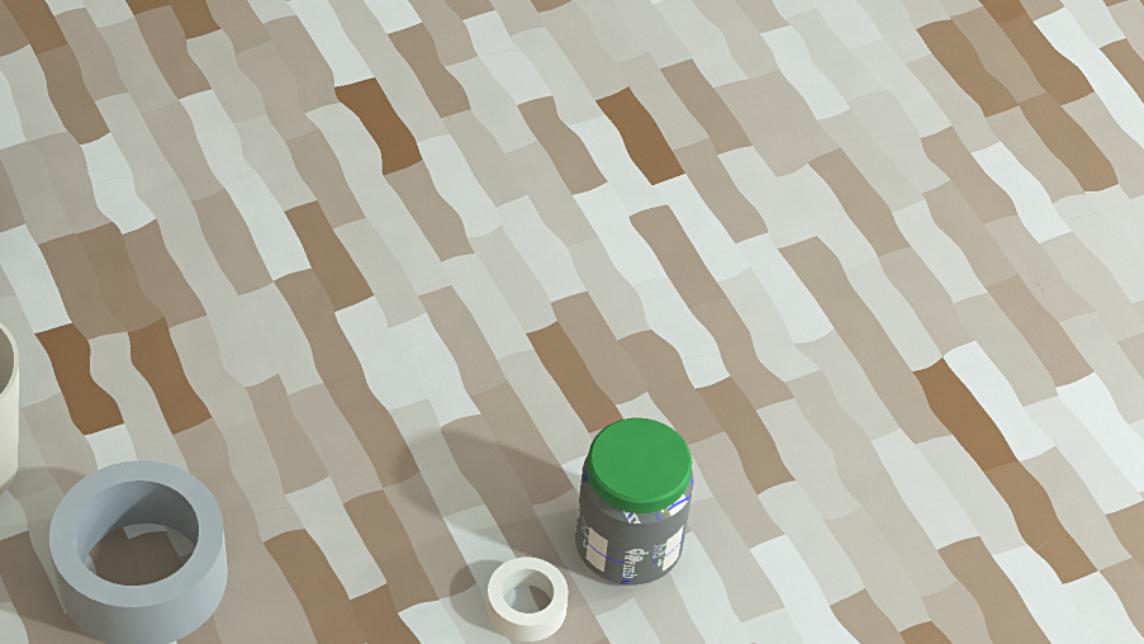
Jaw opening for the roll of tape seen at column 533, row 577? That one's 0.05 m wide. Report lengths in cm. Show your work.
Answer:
Physical size = 5.0 cm (given)
Answer: 5.0 cm
